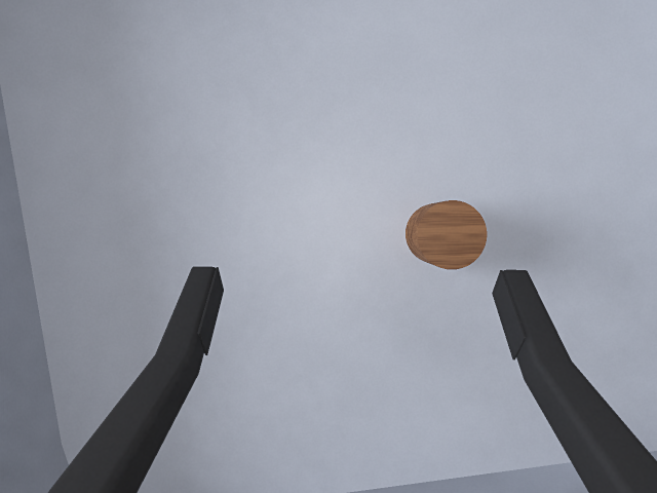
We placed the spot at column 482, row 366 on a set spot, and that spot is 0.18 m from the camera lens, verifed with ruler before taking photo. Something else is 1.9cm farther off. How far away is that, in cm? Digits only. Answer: 19.9
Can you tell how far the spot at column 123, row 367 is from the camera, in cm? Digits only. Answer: 17.9
